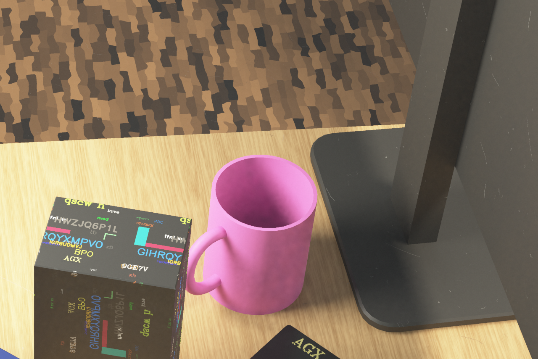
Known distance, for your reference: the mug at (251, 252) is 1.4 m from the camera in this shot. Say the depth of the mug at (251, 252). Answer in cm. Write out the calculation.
Depth ≈ 140.0 cm (your figure)
There's nothing to calculate: the depth is 140.0 cm.
